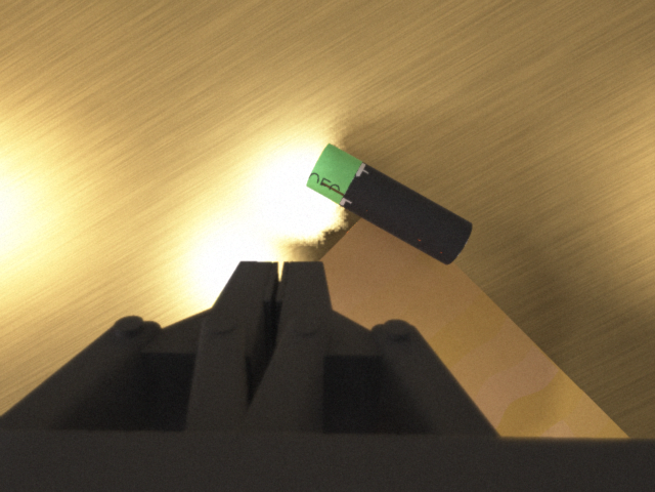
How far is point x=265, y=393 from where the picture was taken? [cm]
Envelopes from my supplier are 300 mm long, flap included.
6.3 centimetres

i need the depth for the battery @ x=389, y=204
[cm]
19.3 centimetres

